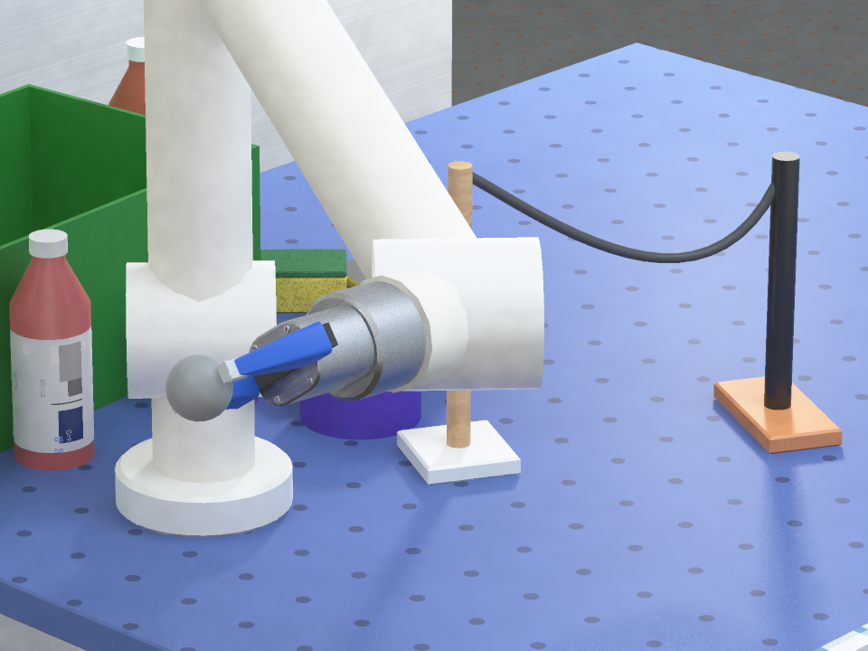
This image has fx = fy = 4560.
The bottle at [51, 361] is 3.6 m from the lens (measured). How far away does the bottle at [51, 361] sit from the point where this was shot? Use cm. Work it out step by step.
Distance = 360.0 cm (given)
No estimate is needed, so the answer is 360.0 cm.
